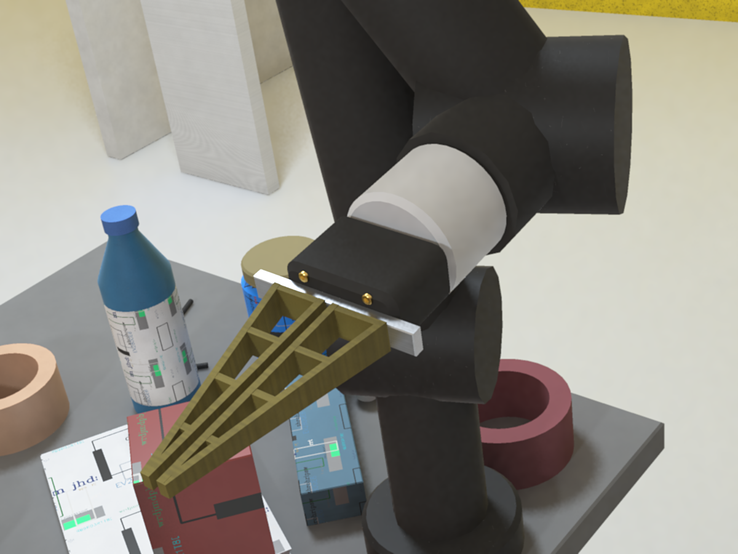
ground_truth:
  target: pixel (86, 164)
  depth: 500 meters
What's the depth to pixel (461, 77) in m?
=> 0.569 meters.
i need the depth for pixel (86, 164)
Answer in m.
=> 500 meters can't be right. It looks like about 3.206 meters.
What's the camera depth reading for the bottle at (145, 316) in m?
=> 1.011 meters.
